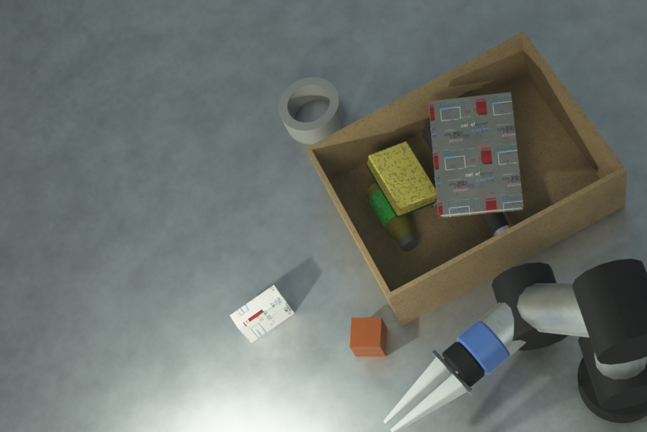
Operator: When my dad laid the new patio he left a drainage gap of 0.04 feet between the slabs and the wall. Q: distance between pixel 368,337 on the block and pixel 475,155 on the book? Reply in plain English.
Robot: About 1.1 feet apart.
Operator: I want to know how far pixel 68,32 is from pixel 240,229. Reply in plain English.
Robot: 2 feet or so.
